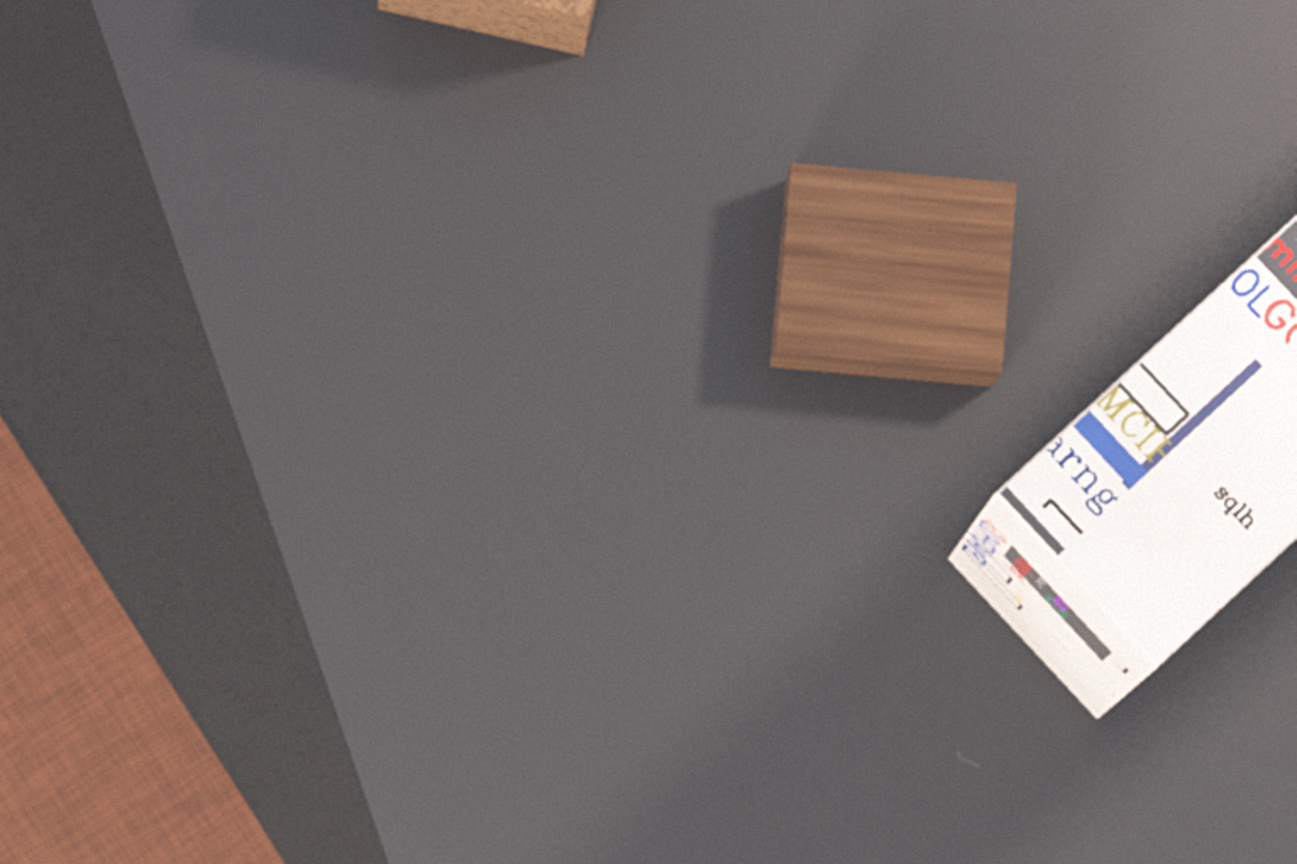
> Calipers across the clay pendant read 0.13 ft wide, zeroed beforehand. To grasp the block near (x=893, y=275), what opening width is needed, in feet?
about 0.2 ft
